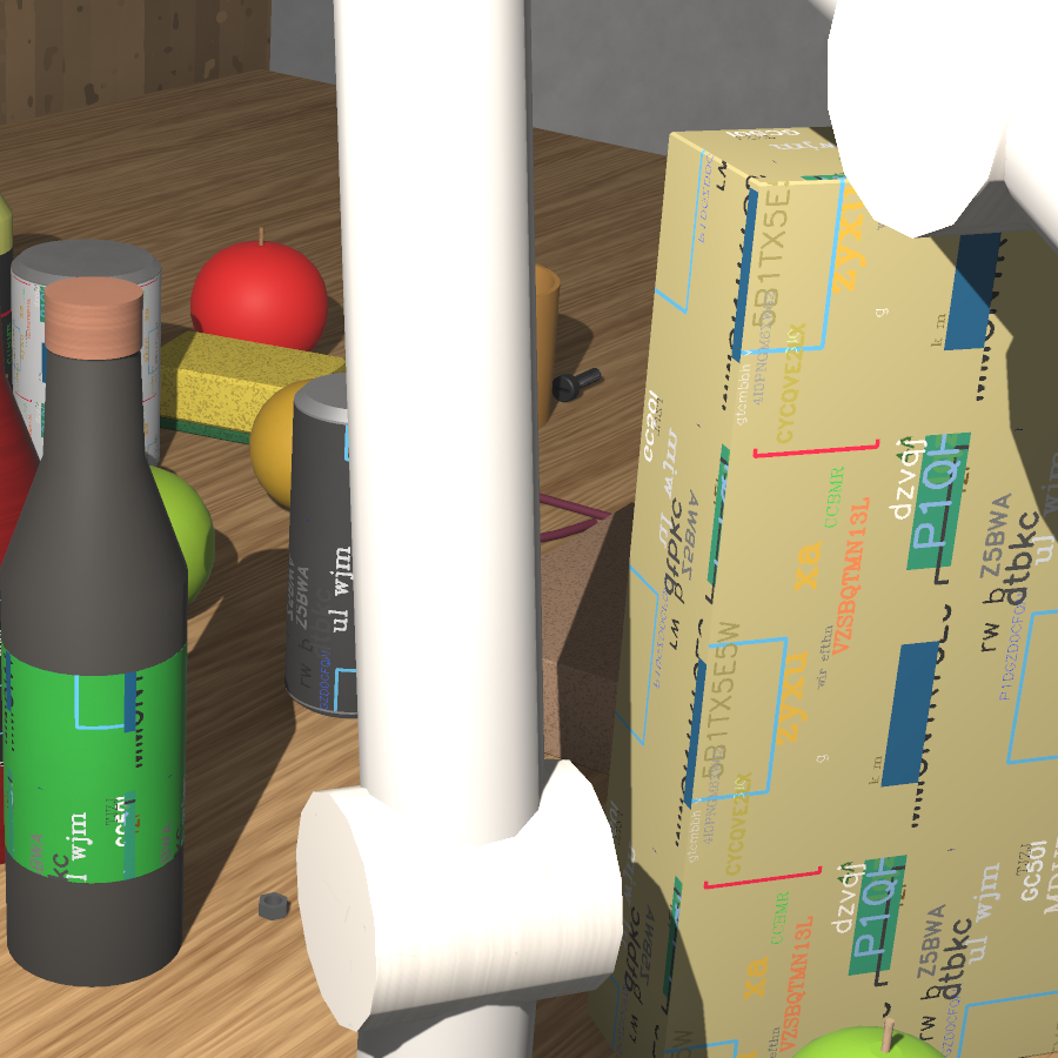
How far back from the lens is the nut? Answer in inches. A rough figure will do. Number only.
33
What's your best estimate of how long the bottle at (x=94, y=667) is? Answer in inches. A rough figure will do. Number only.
9
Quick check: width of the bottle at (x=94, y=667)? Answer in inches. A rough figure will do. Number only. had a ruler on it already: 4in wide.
4
